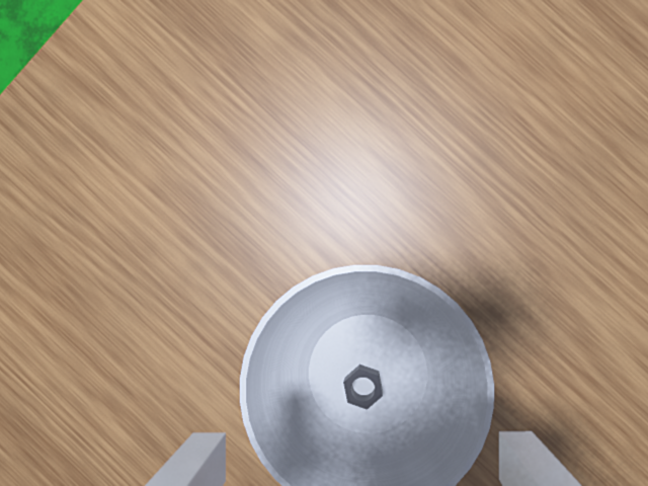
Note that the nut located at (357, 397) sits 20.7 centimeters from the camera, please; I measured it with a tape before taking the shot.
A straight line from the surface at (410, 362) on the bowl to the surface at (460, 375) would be 2.3 centimeters long.
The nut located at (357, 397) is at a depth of 20.7 centimeters.
